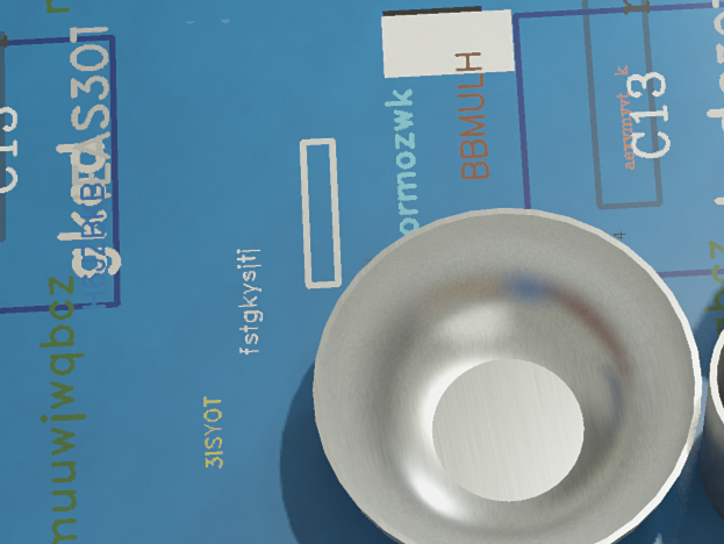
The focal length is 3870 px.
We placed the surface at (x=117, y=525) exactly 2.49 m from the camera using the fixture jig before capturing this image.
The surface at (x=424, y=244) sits 2.48 m from the camera.
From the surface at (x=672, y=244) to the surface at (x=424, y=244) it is 0.18 m.
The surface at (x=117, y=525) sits 2.49 m from the camera.
